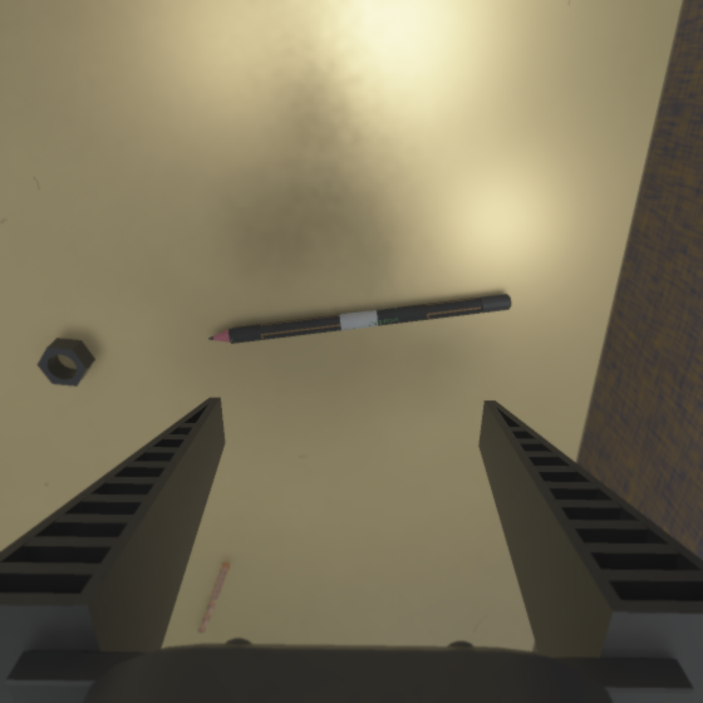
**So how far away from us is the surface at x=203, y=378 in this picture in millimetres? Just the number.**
262

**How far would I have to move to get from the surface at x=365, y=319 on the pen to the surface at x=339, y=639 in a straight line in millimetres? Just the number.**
232

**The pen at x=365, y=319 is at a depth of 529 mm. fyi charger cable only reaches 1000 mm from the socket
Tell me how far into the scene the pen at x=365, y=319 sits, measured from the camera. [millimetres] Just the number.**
529

